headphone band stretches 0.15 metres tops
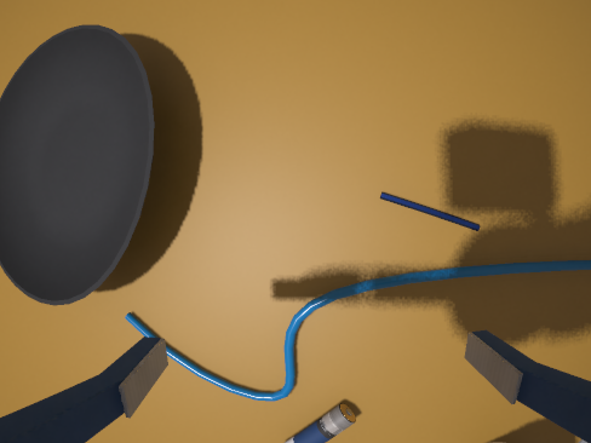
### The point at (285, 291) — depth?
0.186 metres

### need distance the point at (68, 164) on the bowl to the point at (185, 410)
0.193 metres

